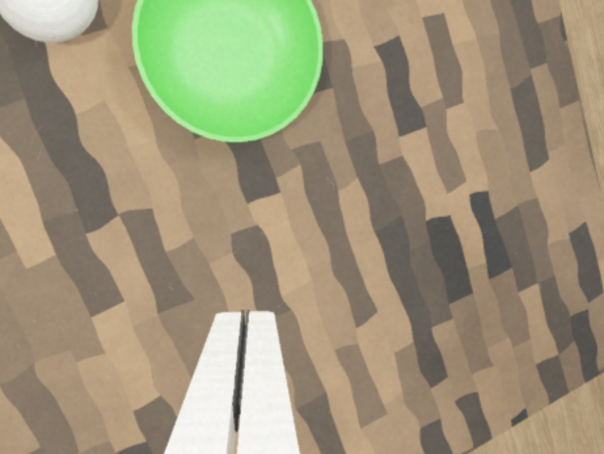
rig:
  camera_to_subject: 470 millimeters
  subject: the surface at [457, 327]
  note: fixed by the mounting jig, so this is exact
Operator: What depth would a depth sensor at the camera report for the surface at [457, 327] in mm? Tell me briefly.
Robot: 470 millimeters.
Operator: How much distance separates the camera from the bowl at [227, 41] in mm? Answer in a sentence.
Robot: It's 379 millimeters away.
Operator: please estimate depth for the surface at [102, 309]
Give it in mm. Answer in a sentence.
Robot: It's 373 millimeters away.
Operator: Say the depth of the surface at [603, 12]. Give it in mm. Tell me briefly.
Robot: Depth: 1534 millimeters.
